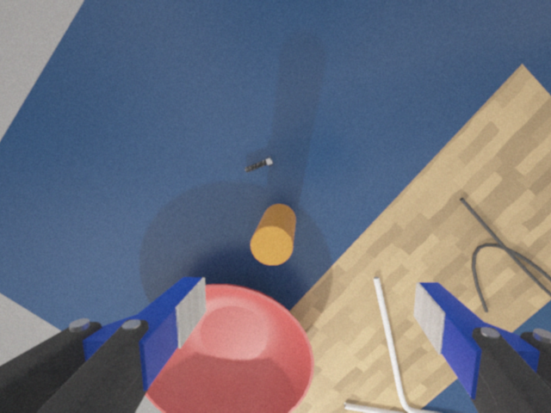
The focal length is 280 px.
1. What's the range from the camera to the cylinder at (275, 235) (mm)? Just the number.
225
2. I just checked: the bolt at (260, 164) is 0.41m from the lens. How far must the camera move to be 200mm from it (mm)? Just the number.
210
